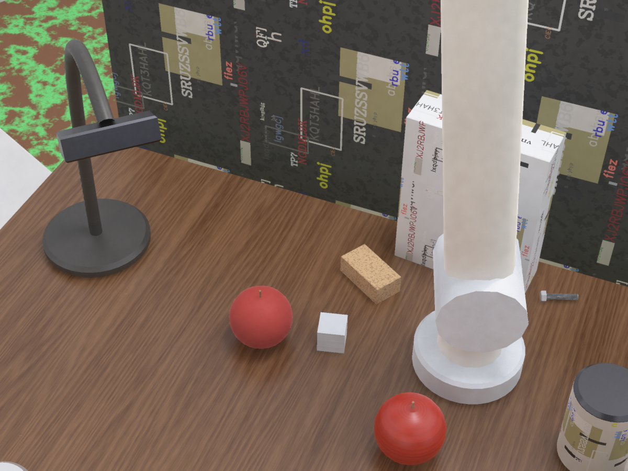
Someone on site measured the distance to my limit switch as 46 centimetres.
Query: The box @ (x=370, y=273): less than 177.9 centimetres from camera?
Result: Yes
